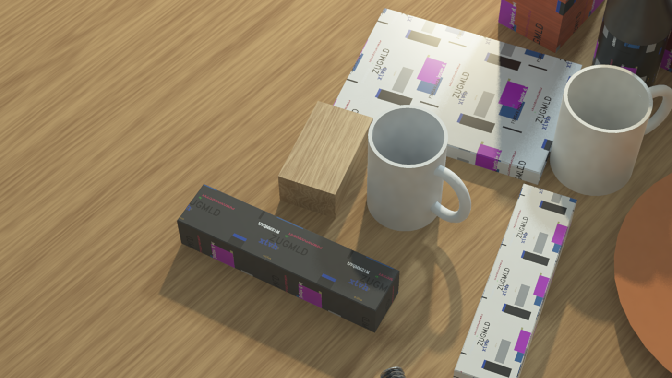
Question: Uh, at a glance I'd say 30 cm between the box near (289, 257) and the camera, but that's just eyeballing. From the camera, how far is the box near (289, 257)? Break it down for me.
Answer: True size: about 5.5 cm
Opposite edges: (273, 286), (301, 227)
Size in the image = sqrt((301 - 273)^2 + (286 - 227)^2) = 65 px
Focal length: about 1250 px
Distance from the camera = focal length * true size / size in the image = 1250 * 5.5 / 65 = 105.8 cm
